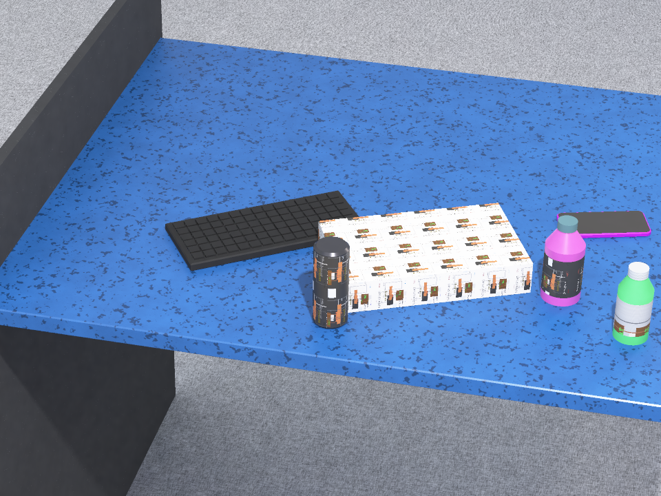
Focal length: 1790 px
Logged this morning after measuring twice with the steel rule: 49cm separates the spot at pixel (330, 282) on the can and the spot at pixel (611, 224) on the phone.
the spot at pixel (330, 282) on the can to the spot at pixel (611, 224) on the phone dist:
49cm
